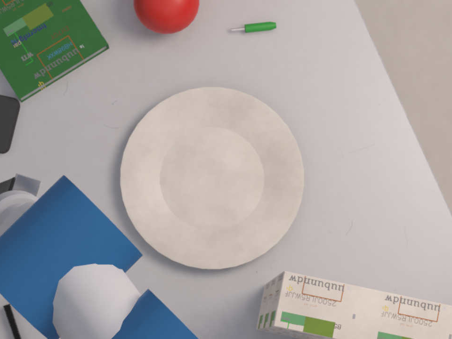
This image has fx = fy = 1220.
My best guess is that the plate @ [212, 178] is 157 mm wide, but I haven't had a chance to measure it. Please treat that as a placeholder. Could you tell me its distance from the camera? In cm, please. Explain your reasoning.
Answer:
True size ≈ 22.0 cm
Opposite edges: (120, 178), (303, 178)
Size in the image = 303 − 120 = 183 px
Distance = focal length × true size ÷ size in the image = 1220 × 22.0 ÷ 183 = 146.7 cm
